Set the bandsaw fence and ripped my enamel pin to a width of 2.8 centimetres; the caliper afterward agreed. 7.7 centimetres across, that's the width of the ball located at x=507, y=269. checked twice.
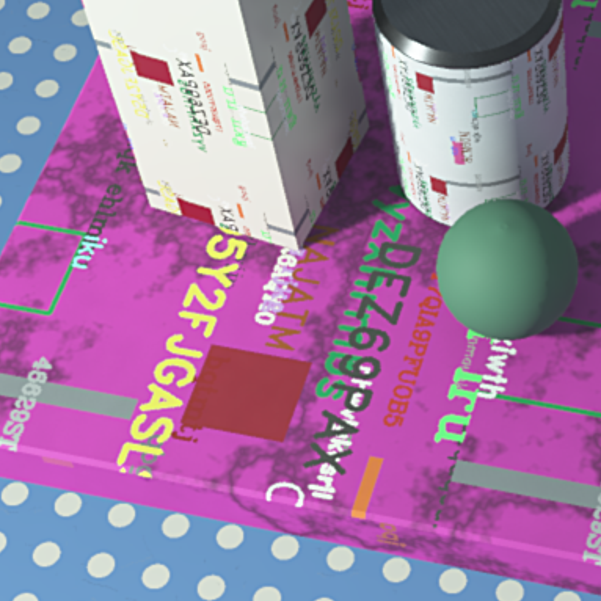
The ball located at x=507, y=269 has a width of 7.7 centimetres.
